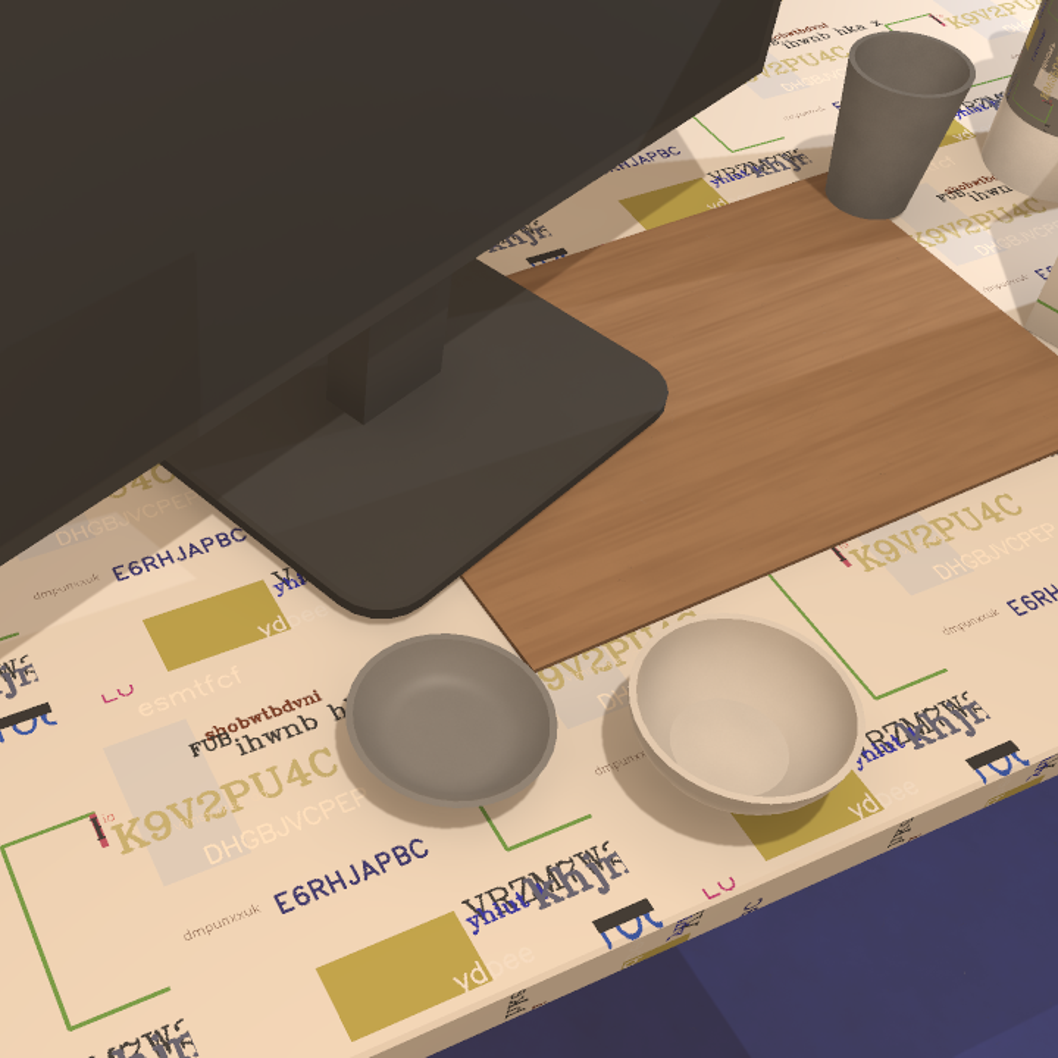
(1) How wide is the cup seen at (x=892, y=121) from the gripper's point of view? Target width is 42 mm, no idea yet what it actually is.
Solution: Roughly 57 mm.
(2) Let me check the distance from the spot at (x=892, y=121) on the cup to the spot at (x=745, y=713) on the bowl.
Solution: Roughly 364 mm.
